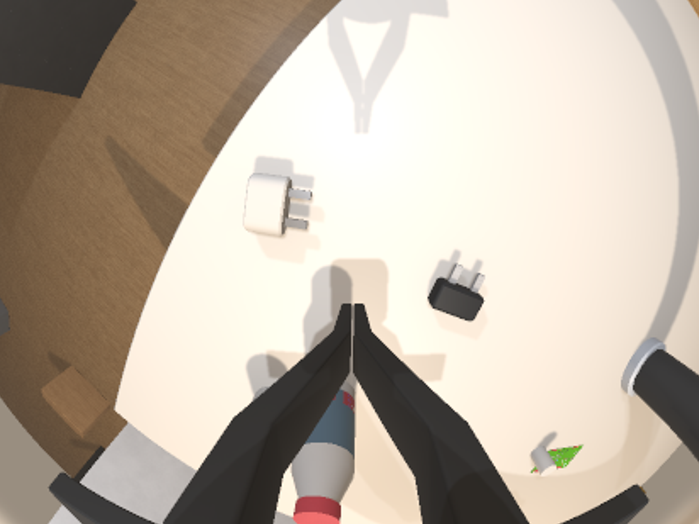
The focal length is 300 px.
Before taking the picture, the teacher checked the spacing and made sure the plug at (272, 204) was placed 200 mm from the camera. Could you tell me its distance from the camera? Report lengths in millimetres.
200 mm from the camera.
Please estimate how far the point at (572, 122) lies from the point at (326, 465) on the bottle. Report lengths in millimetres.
It comes to 336 mm.
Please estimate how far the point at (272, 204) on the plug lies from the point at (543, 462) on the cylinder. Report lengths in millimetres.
I get 437 mm.
